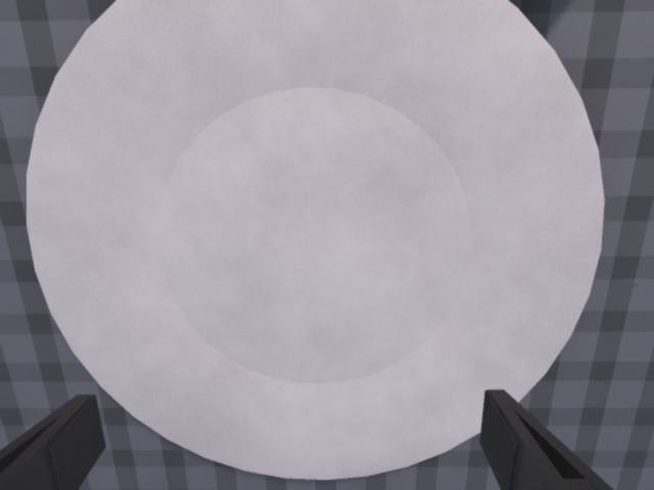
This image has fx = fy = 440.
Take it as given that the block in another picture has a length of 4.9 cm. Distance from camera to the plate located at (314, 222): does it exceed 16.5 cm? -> yes
